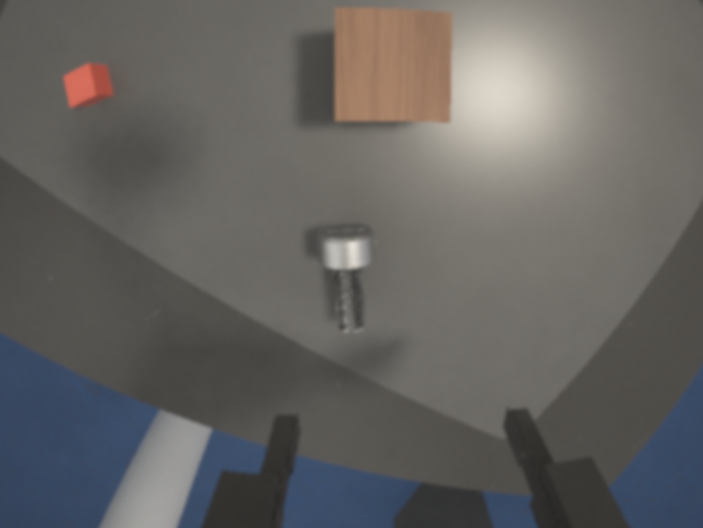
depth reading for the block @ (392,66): 6.1 in
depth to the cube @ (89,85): 7 in
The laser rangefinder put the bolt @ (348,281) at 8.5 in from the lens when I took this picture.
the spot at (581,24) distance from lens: 7.3 in
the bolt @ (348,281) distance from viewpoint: 8.5 in
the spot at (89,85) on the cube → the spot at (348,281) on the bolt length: 7.1 in
